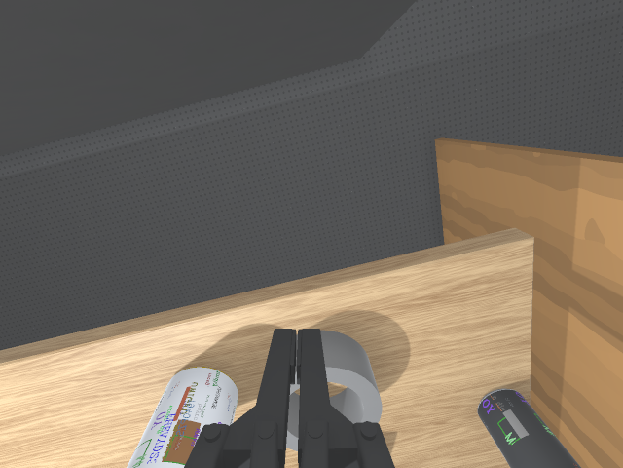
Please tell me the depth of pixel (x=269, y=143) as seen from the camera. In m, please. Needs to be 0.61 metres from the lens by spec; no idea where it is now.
0.833 metres.

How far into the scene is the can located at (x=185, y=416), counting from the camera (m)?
0.25 metres.

